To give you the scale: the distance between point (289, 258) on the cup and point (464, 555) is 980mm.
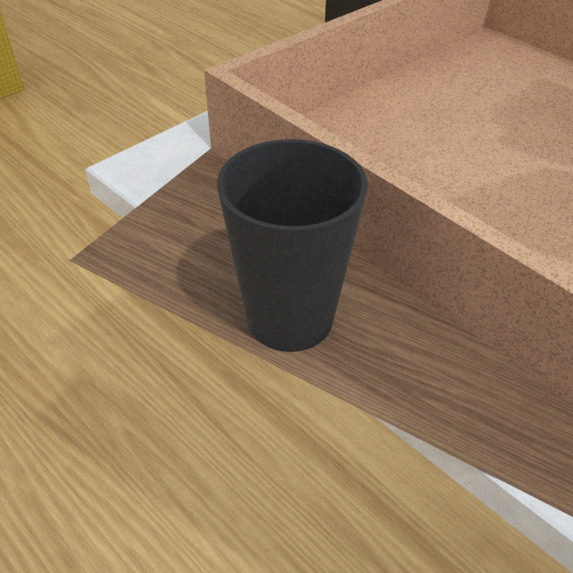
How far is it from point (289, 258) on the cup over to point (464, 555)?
980mm.
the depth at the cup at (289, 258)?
416mm.
